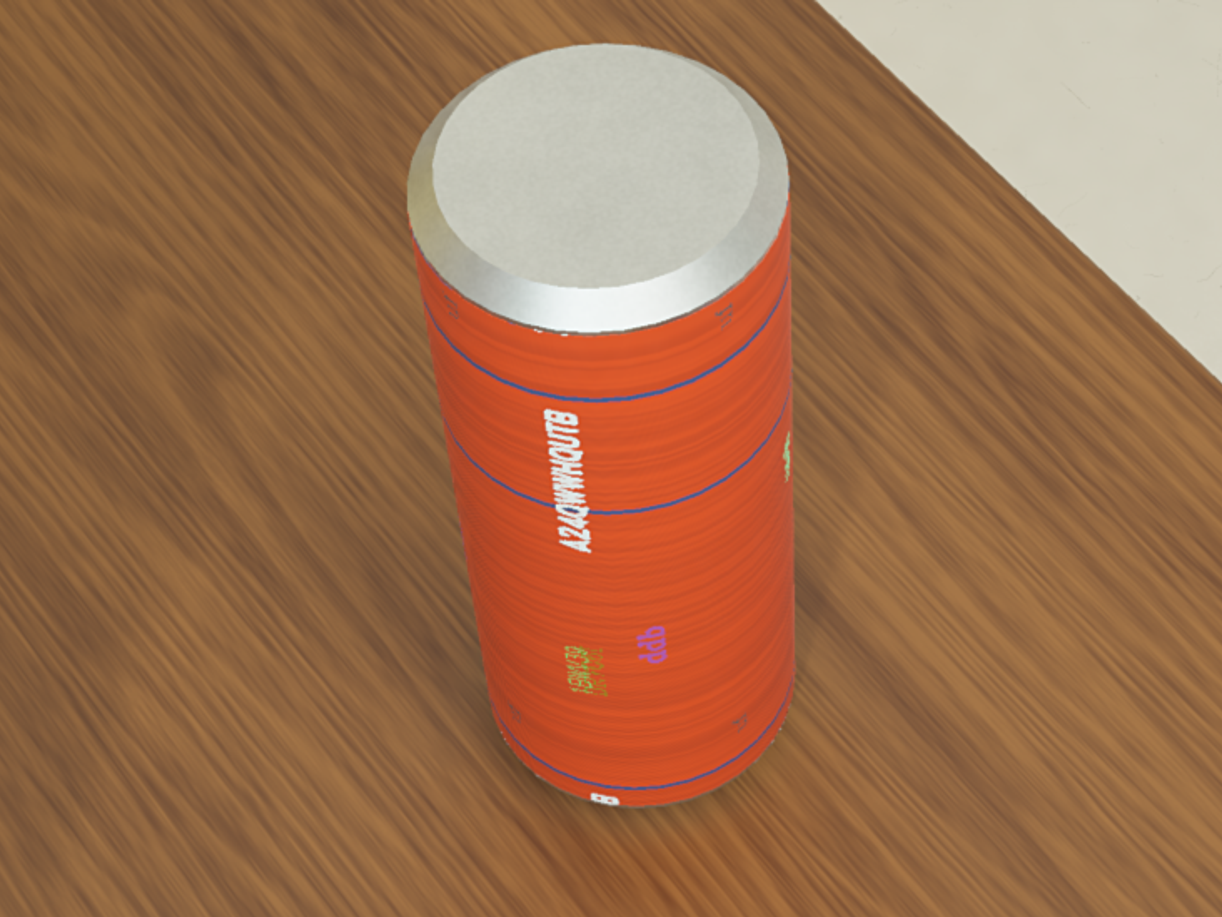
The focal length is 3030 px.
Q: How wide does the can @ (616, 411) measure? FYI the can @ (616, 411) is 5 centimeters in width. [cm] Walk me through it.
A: Actual size = 5.0 cm (your figure)
No estimate is needed, so the answer is 5.0 cm.
